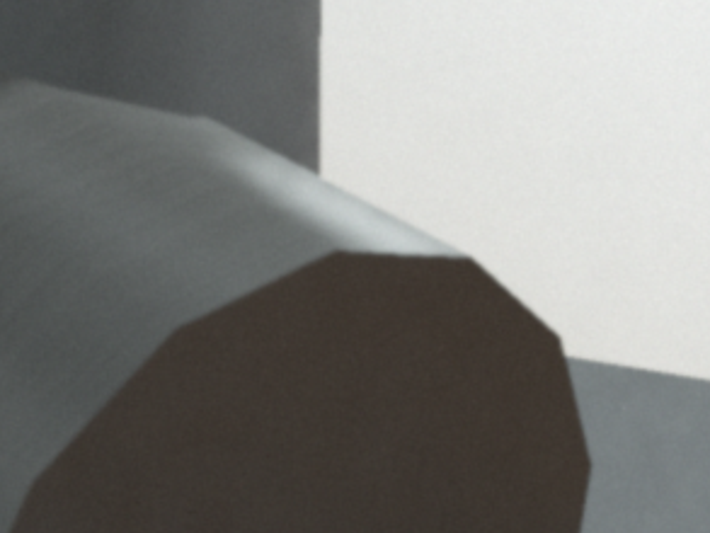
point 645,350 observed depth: 337.1 centimetres
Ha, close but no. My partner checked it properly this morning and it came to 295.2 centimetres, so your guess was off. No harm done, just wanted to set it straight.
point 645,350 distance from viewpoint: 295.2 centimetres
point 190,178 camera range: 26.7 centimetres
